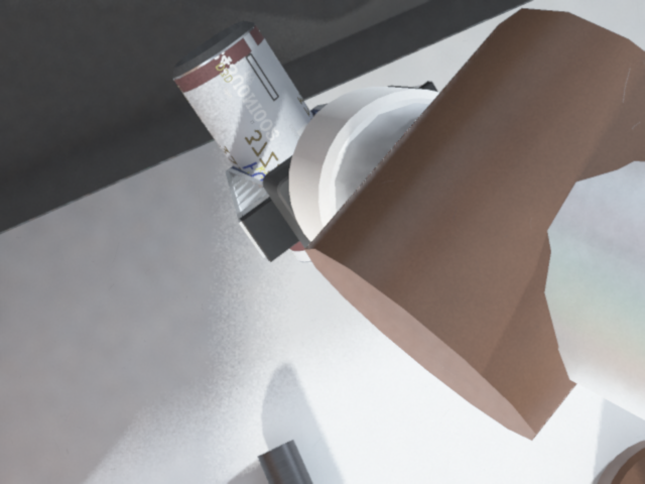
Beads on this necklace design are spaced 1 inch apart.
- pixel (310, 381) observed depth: 25.1 inches.
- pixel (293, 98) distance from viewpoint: 19.6 inches.
